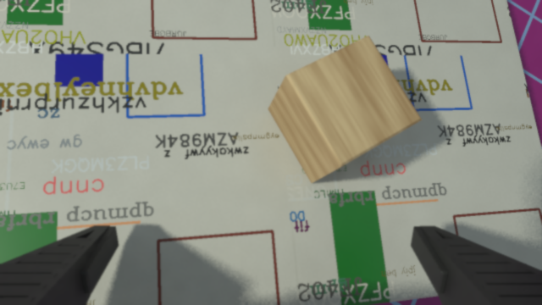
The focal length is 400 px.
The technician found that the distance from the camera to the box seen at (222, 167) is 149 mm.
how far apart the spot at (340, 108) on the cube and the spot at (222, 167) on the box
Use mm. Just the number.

50

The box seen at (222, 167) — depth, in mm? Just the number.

149

